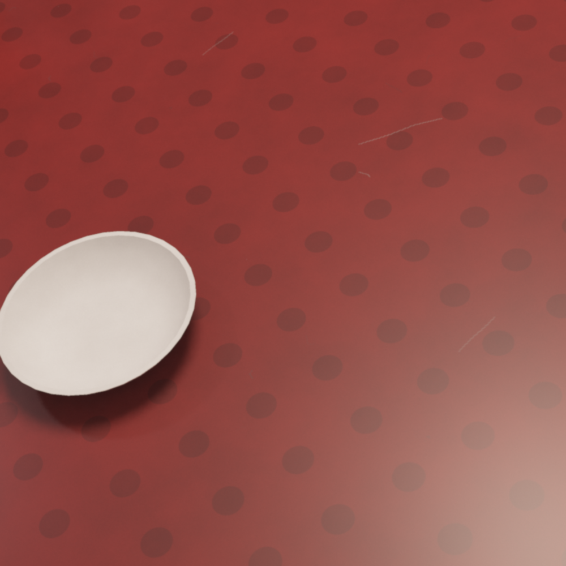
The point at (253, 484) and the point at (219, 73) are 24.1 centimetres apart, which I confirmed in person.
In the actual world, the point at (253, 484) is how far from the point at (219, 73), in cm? 24.1 centimetres.
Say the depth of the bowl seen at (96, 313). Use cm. 51.6 centimetres.
